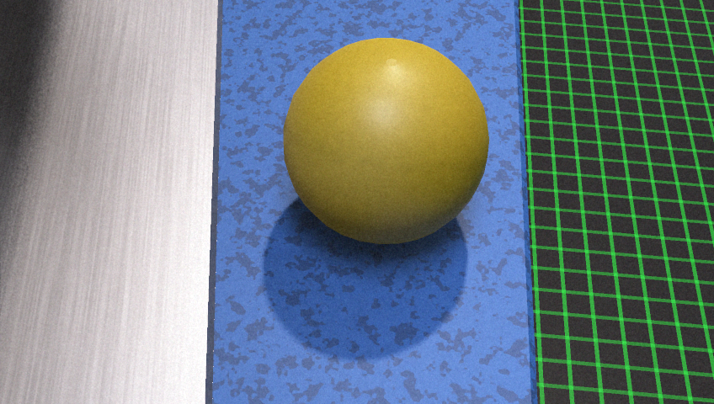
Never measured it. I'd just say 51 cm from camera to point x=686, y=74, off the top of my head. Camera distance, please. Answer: around 158.7 cm
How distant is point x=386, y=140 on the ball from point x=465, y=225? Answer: around 5.7 cm
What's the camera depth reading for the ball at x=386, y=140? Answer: around 22.4 cm
